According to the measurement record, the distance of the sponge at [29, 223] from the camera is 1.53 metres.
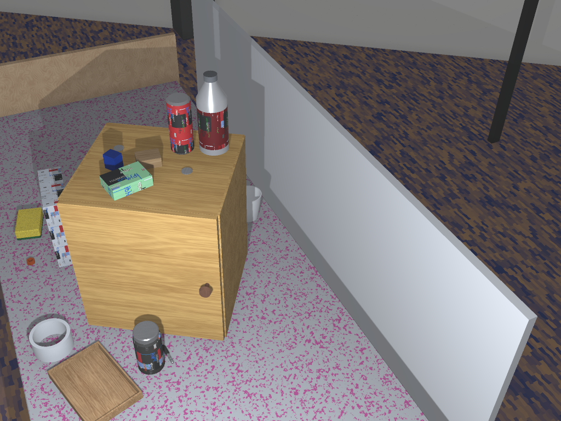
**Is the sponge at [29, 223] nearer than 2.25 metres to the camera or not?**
Yes

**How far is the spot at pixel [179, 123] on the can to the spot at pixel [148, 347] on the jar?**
0.42 metres

